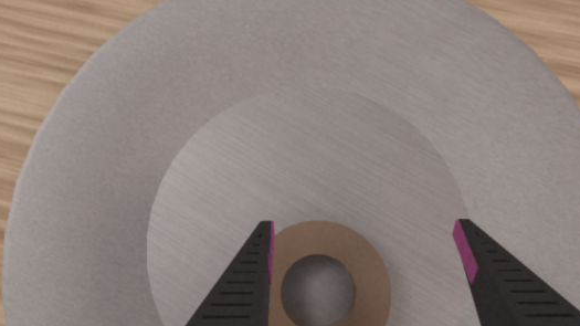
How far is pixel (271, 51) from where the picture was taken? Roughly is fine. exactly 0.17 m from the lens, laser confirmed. 0.17 m.
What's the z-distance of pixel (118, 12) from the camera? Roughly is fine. 0.19 m.
